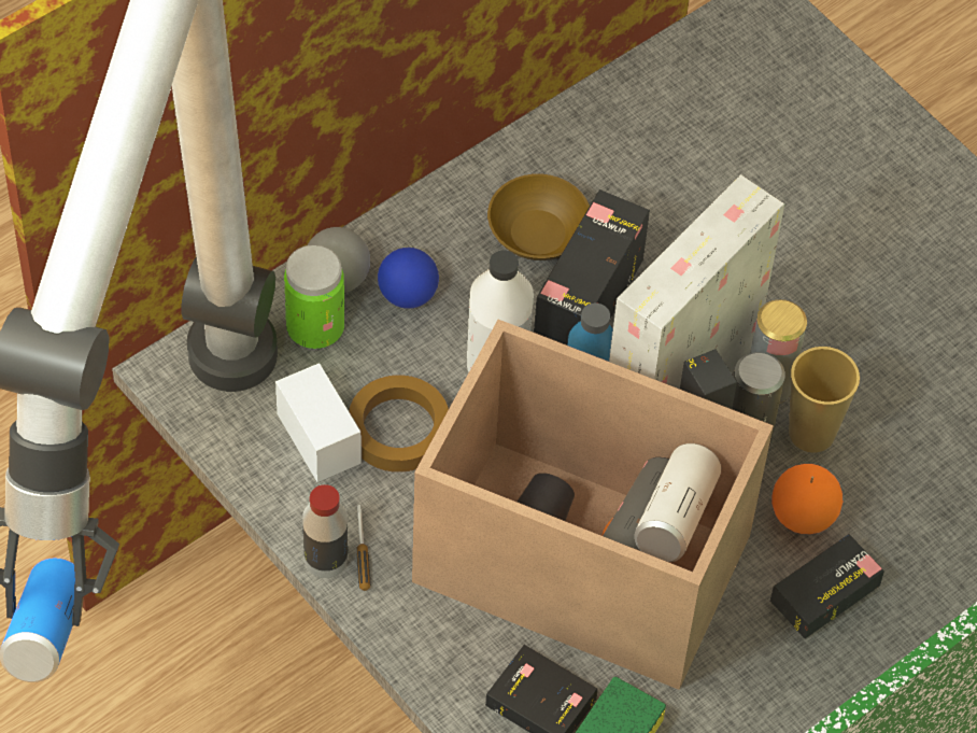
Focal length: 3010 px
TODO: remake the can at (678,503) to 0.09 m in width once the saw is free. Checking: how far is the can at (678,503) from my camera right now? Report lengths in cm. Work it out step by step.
True size ≈ 5.1 cm
Endpoints: (655, 490), (702, 512)
Apparent size = √((702 - 655)² + (512 - 490)²) = 52 px
Depth = focal length · true size / apparent size = 3010 · 5.1 / 52 = 295.2 cm
